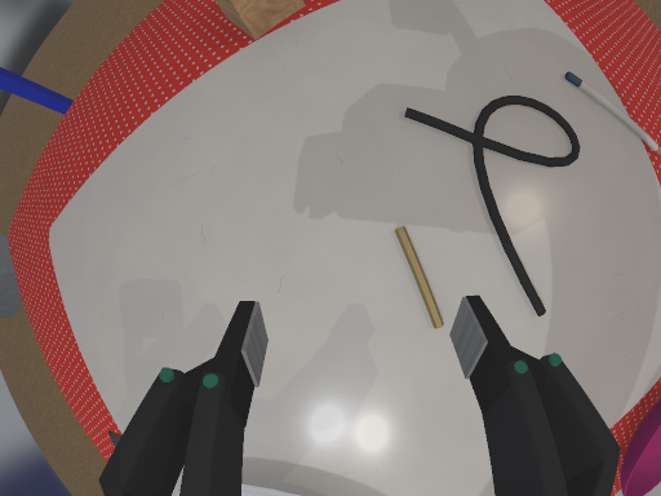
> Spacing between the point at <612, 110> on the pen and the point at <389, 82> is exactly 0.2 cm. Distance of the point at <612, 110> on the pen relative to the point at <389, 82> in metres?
Roughly 0.198 meters. The 0.2 cm figure must have the wrong number or unit.
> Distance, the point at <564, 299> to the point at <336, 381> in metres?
roughly 0.17 meters
